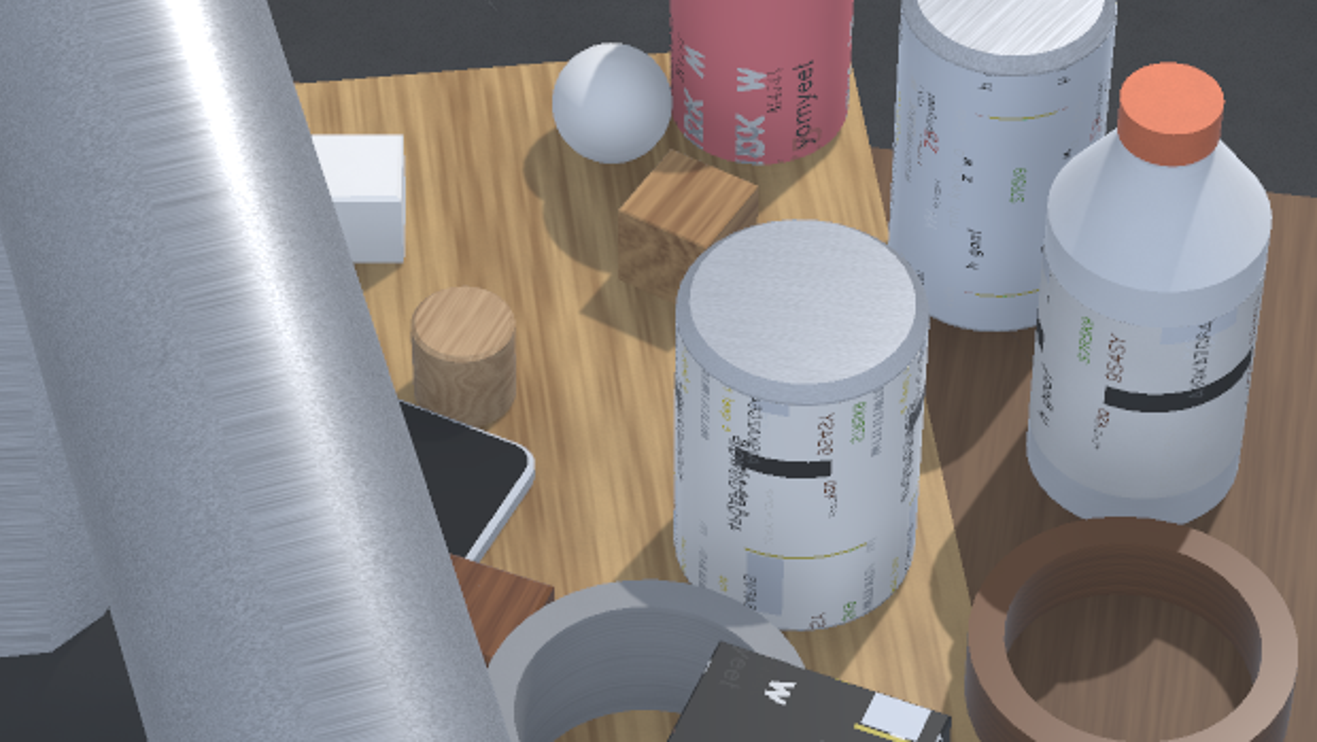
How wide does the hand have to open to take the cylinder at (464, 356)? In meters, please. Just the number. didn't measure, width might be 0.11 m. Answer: 0.03
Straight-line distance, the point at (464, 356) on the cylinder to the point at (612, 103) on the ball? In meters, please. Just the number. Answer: 0.12
